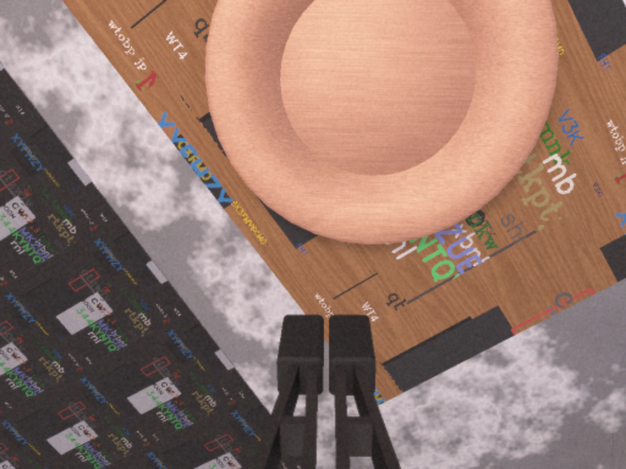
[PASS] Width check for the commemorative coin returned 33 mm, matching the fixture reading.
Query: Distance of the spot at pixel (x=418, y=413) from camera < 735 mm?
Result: Yes.
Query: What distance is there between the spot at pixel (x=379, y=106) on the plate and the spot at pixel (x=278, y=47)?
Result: Approximately 83 mm.
